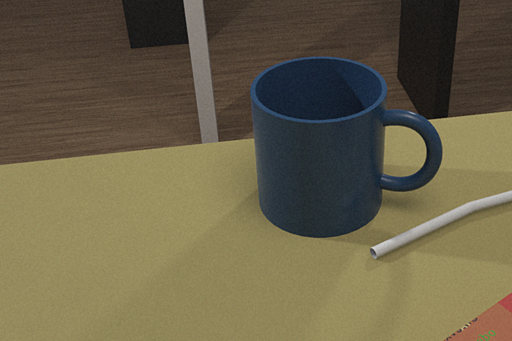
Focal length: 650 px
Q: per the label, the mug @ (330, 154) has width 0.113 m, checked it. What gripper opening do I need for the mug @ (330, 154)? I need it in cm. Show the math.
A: Actual size ≈ 11.3 cm (from the question)
There's nothing to calculate: the width is 11.3 cm.
